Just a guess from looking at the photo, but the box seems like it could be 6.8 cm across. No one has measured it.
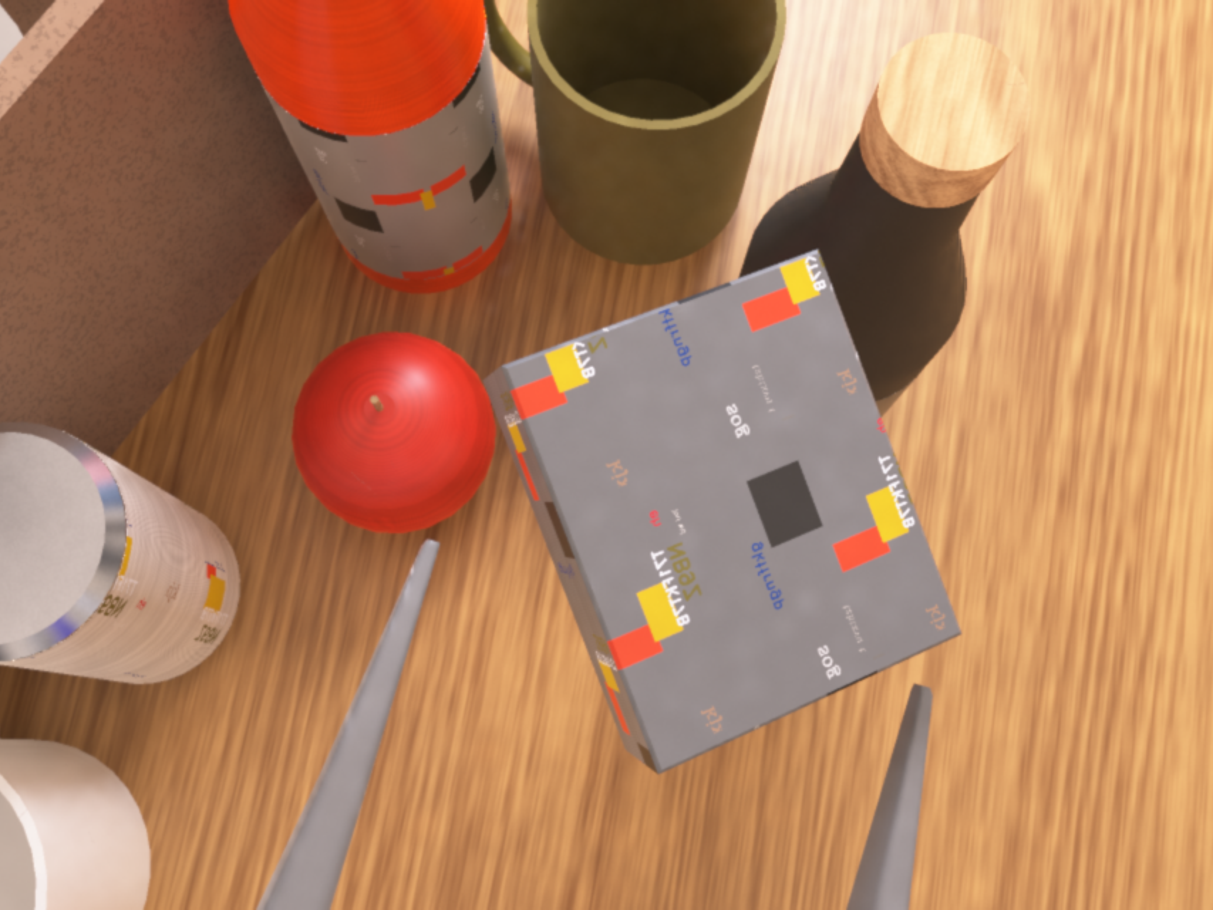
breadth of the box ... 7.1 cm.
